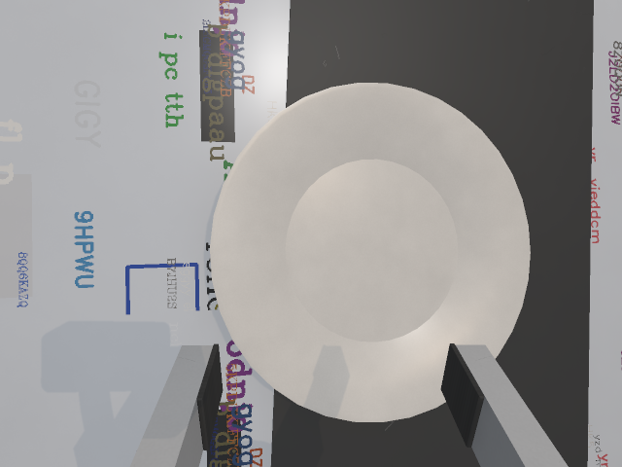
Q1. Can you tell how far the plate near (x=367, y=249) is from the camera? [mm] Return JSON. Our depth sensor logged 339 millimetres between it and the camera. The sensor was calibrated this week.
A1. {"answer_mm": 339}

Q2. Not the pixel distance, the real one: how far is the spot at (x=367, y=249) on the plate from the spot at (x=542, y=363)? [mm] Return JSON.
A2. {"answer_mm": 216}

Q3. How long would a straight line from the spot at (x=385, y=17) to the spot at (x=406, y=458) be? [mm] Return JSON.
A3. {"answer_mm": 404}

